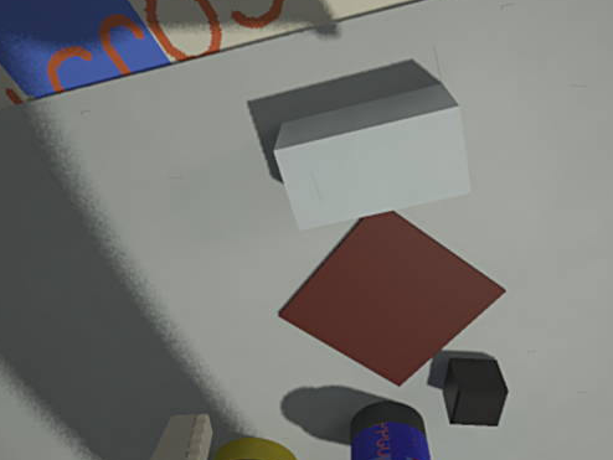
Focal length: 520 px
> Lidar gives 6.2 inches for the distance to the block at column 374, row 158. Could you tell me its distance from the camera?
6.2 inches
